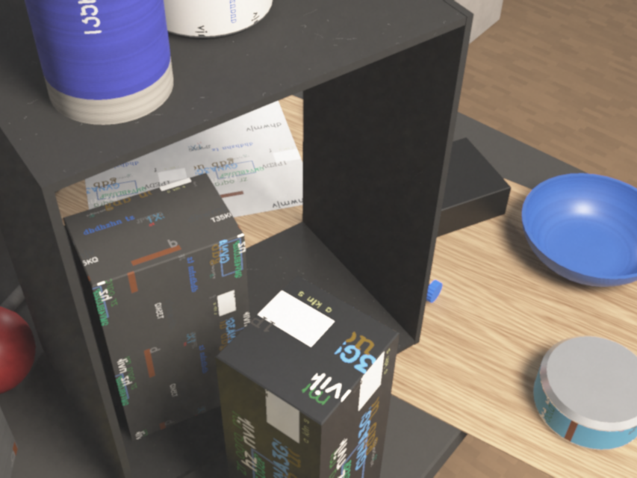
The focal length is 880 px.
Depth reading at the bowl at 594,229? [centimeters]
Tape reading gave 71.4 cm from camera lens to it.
71.4 cm

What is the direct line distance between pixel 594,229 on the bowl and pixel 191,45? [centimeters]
41.6 cm

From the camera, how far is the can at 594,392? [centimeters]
57.4 cm

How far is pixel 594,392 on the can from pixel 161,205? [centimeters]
30.2 cm

